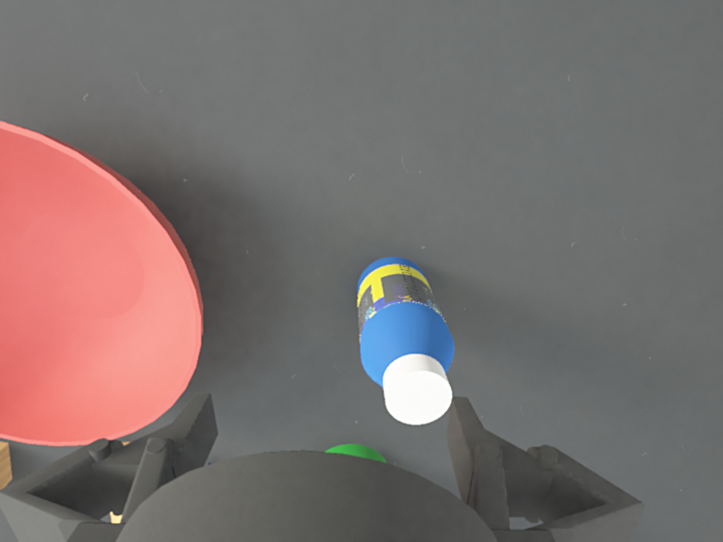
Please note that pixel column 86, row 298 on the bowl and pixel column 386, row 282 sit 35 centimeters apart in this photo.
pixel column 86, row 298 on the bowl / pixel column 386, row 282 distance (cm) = 35
